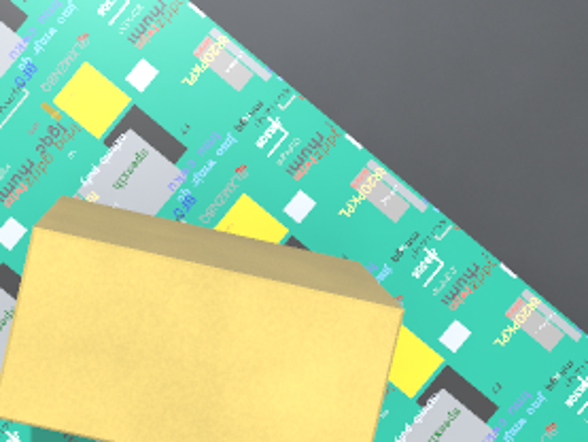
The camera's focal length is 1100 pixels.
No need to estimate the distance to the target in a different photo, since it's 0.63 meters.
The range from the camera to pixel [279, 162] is 0.279 meters.
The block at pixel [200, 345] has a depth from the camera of 0.225 meters.
